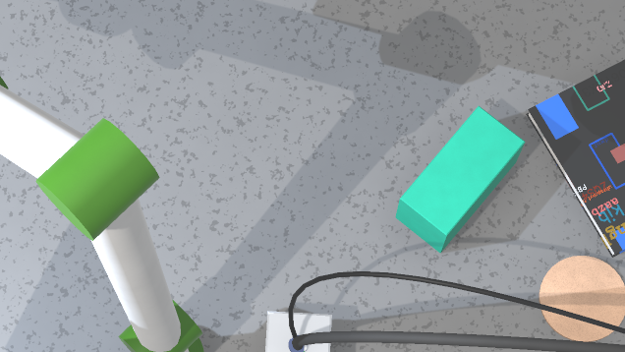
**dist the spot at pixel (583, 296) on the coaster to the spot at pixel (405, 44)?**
32cm

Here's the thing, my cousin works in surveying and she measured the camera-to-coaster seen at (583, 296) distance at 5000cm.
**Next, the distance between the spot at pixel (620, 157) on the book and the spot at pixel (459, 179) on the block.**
18.5cm

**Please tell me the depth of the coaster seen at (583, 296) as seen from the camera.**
Roughly 168cm. The 5000cm figure must have the wrong number or unit.

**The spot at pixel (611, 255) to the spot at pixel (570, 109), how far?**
15.5cm

